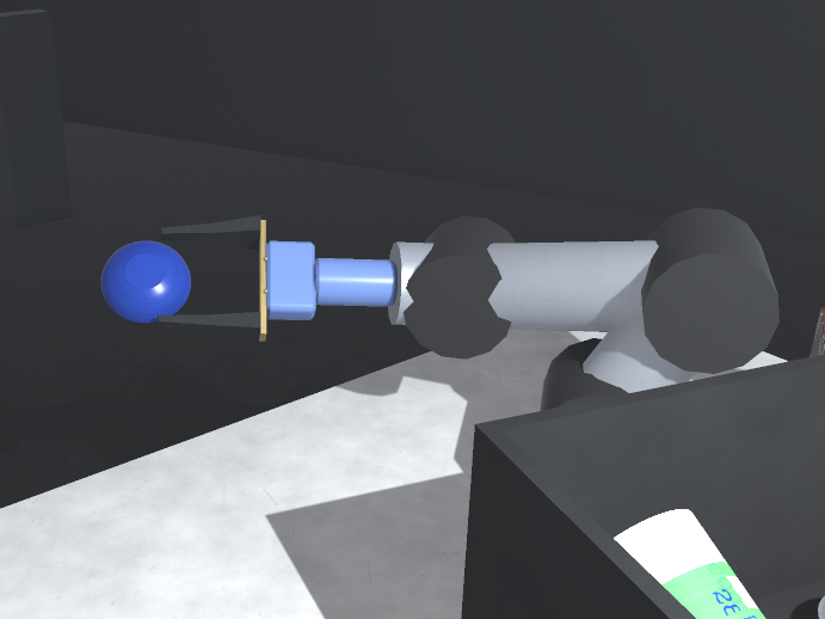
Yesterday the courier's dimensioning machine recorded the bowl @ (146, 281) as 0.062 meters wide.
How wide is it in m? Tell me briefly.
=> According to the information above, 0.062 meters.
